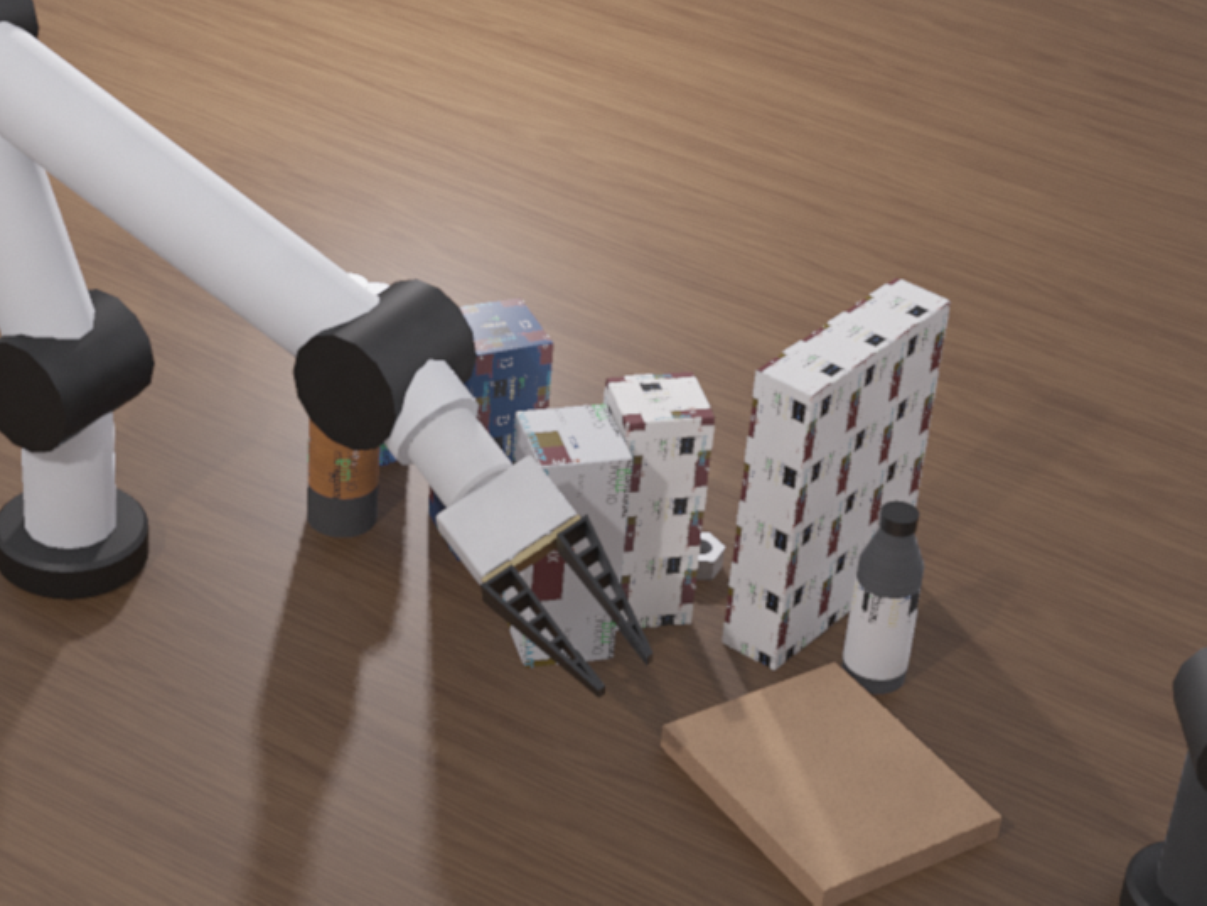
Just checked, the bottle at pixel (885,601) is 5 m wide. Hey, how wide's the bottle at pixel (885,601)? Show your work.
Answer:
5 m can't be right, so I'll go by the picture.
Distance ≈ 212.4 cm
Opposite edges: (853, 591), (918, 602)
Apparent span = √((918 − 853)² + (602 − 591)²) = 66 px
Focal length ≈ 2730 px
Actual span = distance × apparent span / focal length = 212.4 × 66 / 2730 = 5.1 cm
